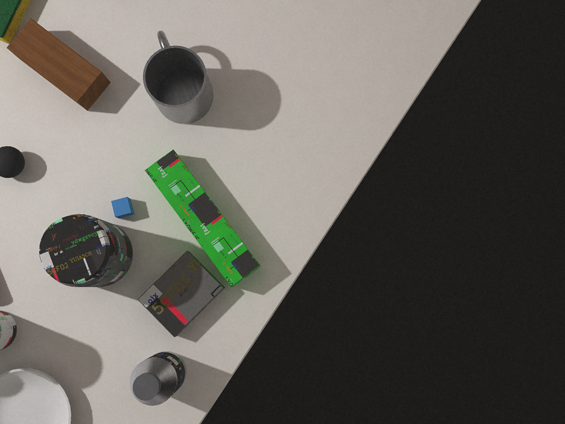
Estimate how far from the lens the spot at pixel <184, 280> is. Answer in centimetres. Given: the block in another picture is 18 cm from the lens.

88 cm.

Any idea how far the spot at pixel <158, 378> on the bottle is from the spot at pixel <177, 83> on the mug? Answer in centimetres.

40 cm.

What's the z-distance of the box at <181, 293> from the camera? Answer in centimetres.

88 cm.

